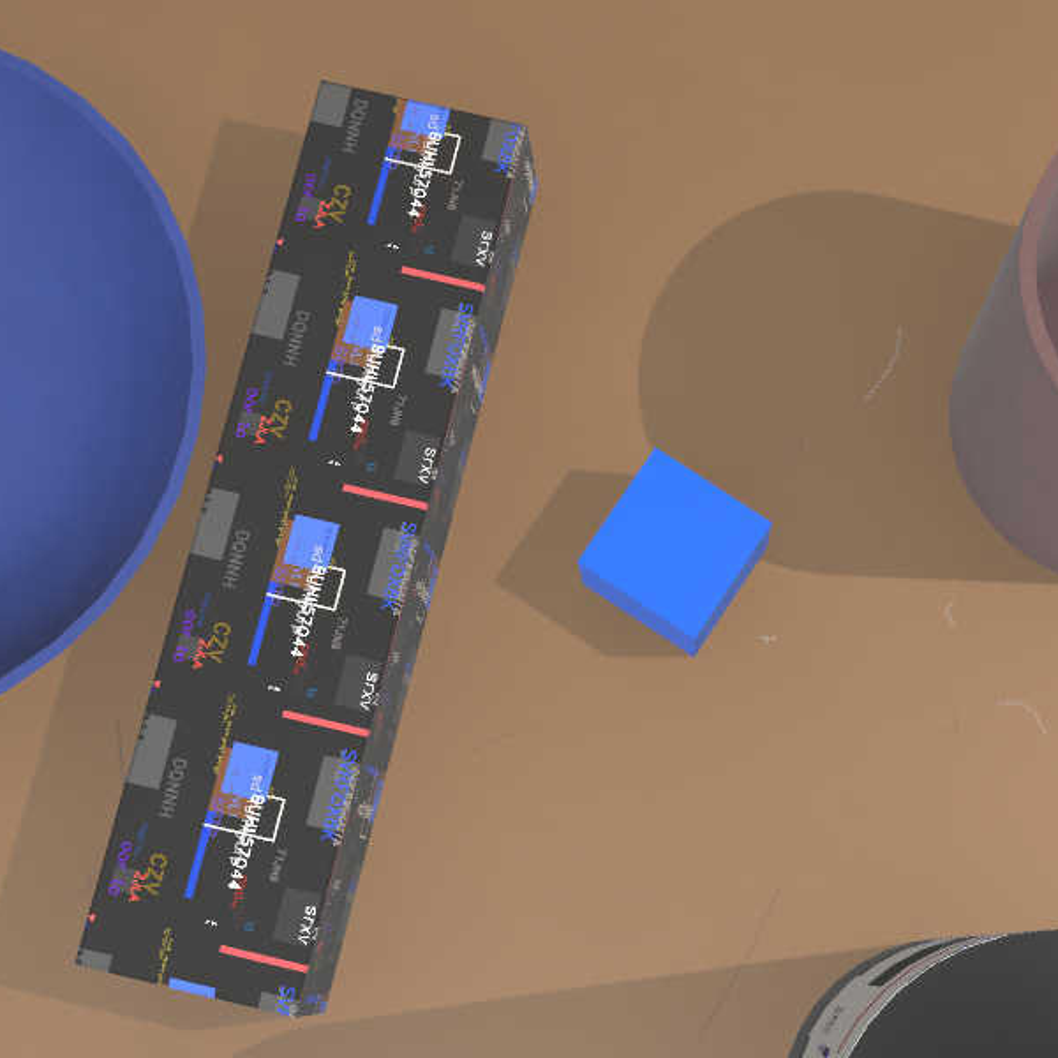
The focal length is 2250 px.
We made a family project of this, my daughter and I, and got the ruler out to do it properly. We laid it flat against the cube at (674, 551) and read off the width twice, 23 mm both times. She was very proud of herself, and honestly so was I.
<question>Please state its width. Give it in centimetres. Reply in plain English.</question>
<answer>The answer is 2.3 centimeters.</answer>
